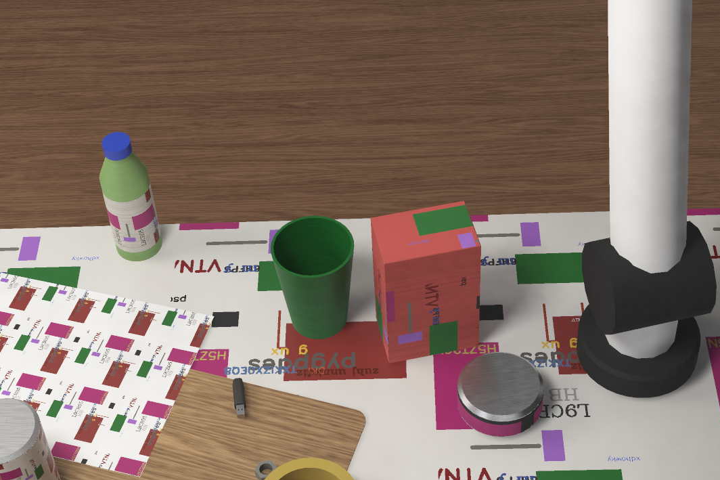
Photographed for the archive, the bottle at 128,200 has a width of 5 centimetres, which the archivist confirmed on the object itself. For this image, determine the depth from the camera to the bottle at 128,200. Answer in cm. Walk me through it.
Physical span ≈ 5.0 cm (as stated)
Opposite edges: (105, 201), (151, 191)
Span in pixels = √((151 - 105)² + (201 - 191)²) = 47 px
Focal length ≈ 1450 px
Distance from the camera = focal length × physical span / span in pixels = 1450 × 5.0 / 47 = 154.3 cm
